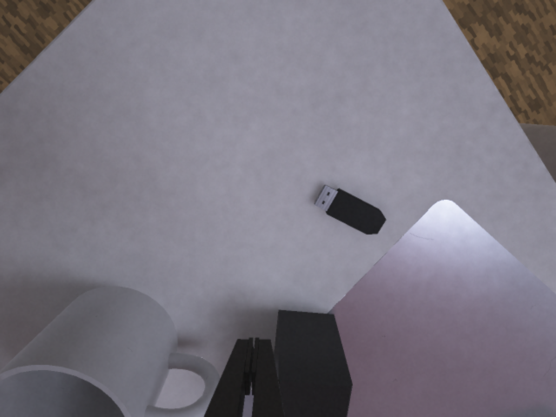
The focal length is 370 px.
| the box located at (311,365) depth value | 0.2 metres |
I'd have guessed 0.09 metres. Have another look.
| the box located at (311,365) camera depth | 0.2 metres |
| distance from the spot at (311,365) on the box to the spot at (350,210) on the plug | 0.09 metres |
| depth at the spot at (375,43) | 0.21 metres |
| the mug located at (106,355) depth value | 0.19 metres |
